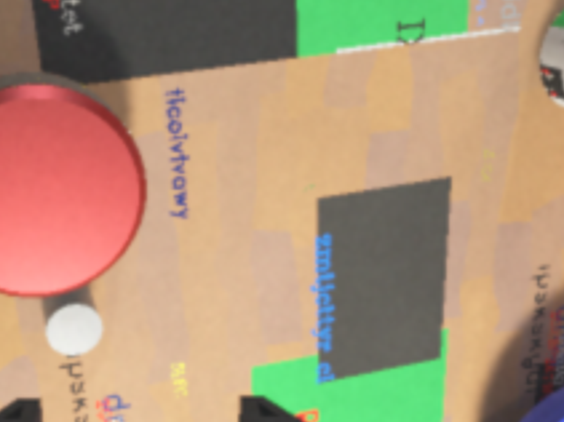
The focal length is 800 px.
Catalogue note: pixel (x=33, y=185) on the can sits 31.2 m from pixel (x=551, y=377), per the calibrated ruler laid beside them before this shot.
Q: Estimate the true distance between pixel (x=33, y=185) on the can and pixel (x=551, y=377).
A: About 31.2 centimeters, going by the photo. Is 31.2 m a typo?
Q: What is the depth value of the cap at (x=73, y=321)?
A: ~32 centimeters
